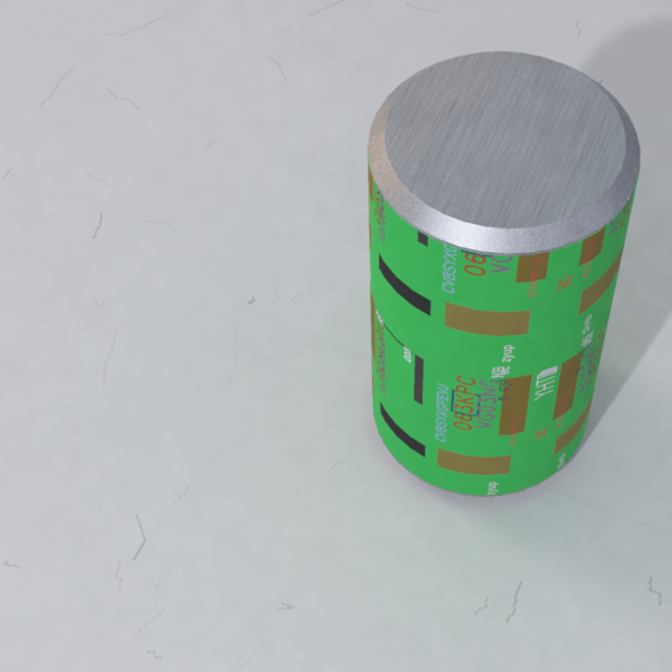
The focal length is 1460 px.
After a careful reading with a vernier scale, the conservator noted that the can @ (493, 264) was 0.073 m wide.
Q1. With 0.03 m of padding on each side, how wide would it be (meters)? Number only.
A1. 0.133

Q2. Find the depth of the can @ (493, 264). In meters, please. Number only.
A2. 0.387

